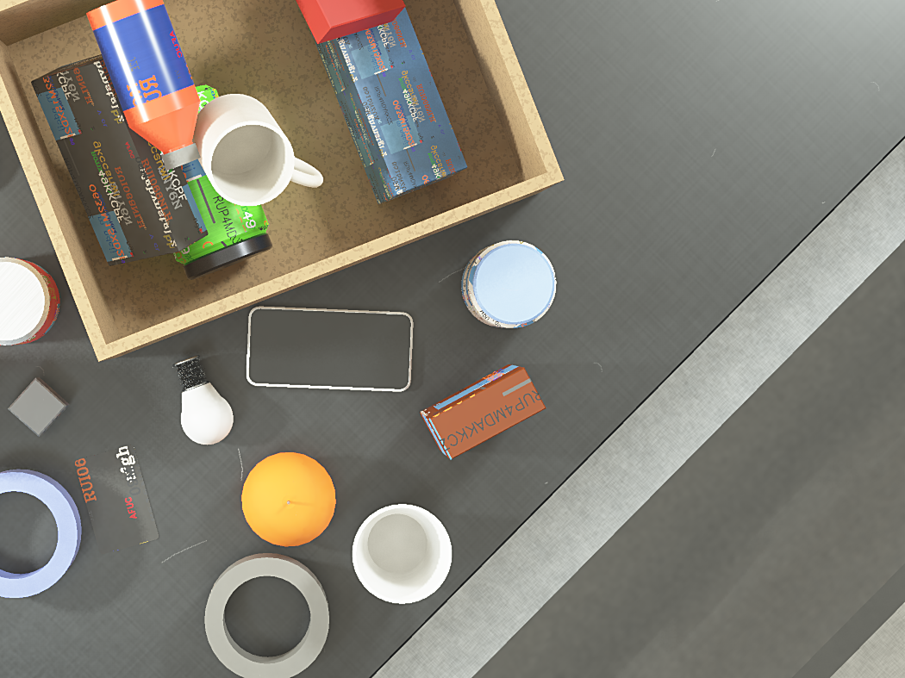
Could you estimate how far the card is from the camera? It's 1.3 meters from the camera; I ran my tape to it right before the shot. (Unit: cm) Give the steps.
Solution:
Depth = 130.0 cm, as given
No estimate is needed, so the answer is 130.0 cm.
